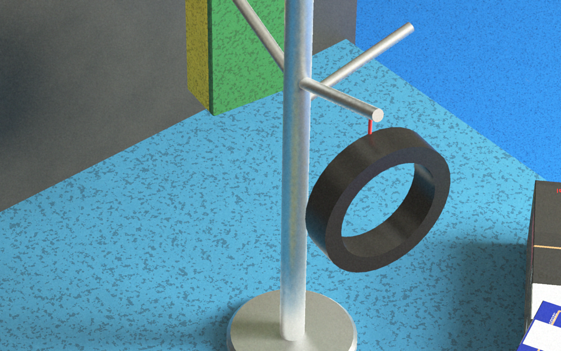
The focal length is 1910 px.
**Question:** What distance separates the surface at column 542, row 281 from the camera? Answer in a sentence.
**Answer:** In camera coordinates, the surface at column 542, row 281 has a depth of 1.44m.

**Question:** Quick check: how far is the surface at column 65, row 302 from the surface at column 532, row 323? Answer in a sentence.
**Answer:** Measured point to point, the surface at column 65, row 302 and the surface at column 532, row 323 are 0.41m apart.

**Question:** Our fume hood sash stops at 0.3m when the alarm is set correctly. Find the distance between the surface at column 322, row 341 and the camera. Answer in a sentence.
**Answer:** The distance from the camera to the surface at column 322, row 341 is 1.47m.

